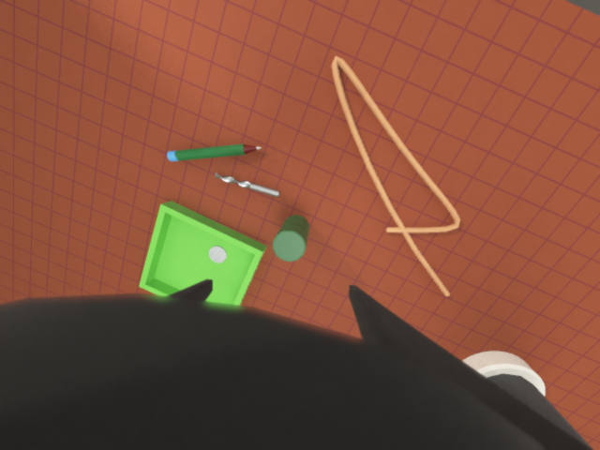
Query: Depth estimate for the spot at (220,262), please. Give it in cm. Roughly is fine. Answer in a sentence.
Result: The spot at (220,262) sits about 26 centimetres away.
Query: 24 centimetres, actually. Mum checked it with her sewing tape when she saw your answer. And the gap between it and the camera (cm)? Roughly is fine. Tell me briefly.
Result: From what you told me, 24 centimetres.
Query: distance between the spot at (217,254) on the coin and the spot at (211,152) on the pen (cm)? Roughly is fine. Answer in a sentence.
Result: It comes to 10 centimetres.
